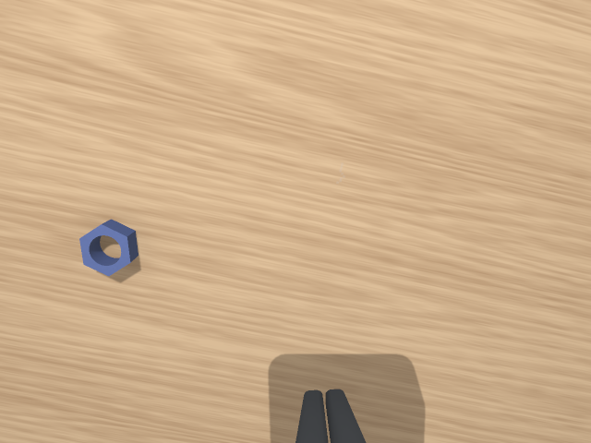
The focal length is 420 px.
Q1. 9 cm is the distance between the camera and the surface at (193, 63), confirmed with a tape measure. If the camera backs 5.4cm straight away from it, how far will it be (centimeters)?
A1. It works out to 14.4cm.

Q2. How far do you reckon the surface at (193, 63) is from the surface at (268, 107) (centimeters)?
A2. 1.8cm

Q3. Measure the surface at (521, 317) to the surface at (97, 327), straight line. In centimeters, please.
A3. I get 10.5cm.

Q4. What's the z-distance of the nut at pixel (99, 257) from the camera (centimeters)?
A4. Depth: 9.6cm.

